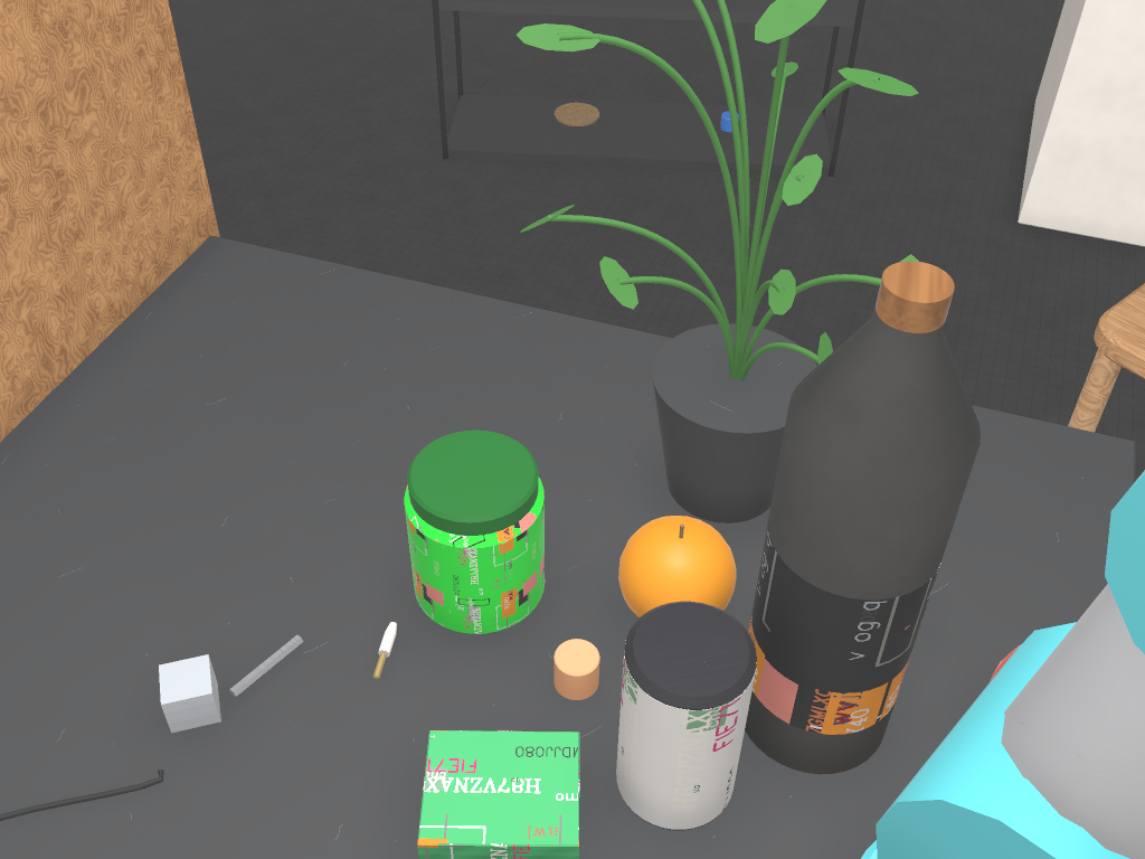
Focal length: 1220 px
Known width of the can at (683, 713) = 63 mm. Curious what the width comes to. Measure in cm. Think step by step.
Physical size ≈ 6.3 cm (as stated)
There's nothing to calculate: the width is 6.3 cm.
